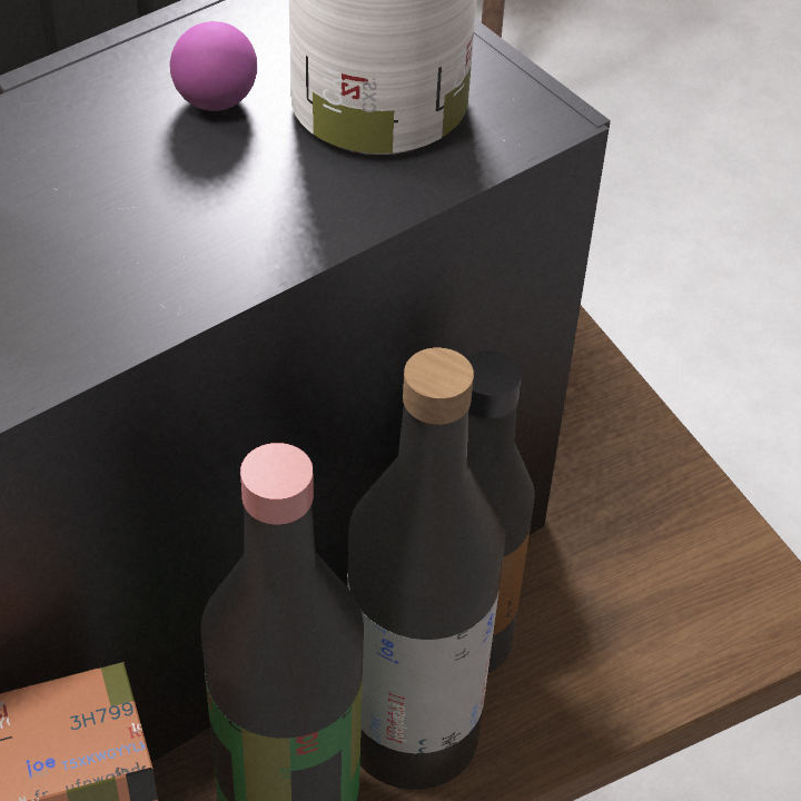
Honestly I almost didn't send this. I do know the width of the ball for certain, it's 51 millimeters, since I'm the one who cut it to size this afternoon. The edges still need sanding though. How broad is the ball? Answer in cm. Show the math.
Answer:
Real size ≈ 5.1 cm (as stated)
Answer: 5.1 cm
